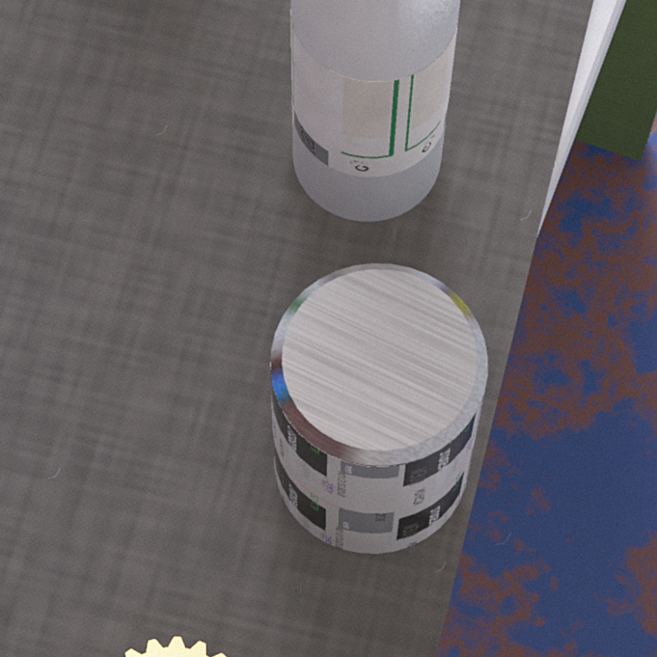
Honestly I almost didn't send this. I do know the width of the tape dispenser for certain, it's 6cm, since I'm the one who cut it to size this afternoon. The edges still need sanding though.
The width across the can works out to 7cm.
